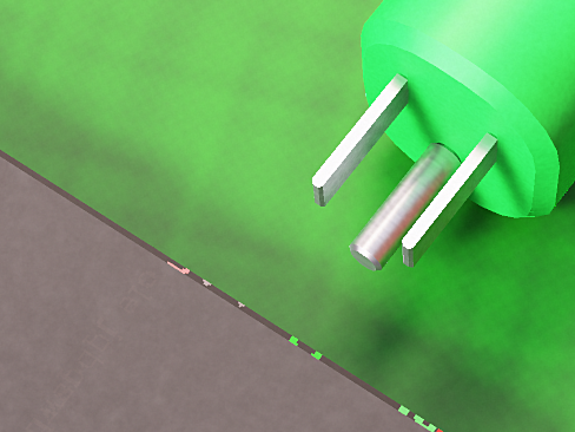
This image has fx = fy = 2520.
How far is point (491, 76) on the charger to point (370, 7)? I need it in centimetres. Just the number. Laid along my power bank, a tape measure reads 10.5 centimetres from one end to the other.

4.6

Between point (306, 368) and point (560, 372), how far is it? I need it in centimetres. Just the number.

3.3

